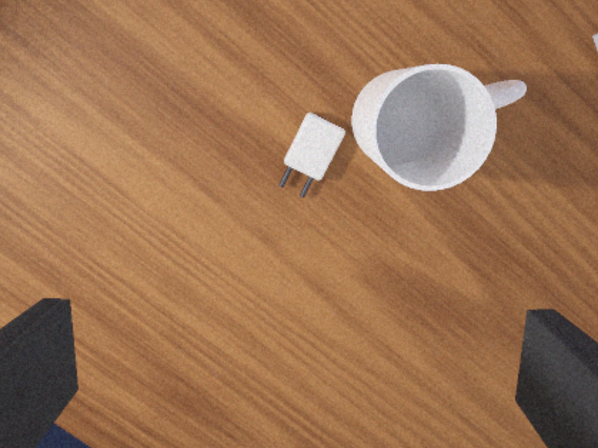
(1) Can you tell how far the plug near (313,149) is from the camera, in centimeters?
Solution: 40.2 centimetres
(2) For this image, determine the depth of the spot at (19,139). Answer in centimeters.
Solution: 41.1 centimetres
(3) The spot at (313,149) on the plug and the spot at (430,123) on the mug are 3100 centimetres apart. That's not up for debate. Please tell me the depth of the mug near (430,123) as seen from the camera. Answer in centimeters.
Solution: 41 centimetres
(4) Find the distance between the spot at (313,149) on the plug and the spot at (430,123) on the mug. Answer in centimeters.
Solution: About 9.7 centimetres, going by the photo. Is 3100 centimetres a typo?
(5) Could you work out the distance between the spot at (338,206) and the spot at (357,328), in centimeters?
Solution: 11.4 centimetres
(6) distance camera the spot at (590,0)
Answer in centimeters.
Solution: 39.1 centimetres
